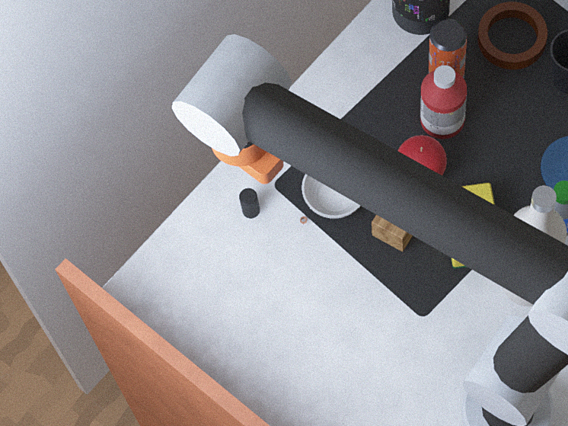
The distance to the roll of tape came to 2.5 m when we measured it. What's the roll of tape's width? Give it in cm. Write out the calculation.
Distance ≈ 250.0 cm (as stated)
Edge pixels: (478, 35), (547, 35)
Span in the image = 547 - 478 = 69 px
Focal length ≈ 1630 px
Physical span = distance × span in the image / focal length = 250.0 × 69 / 1630 = 10.6 cm
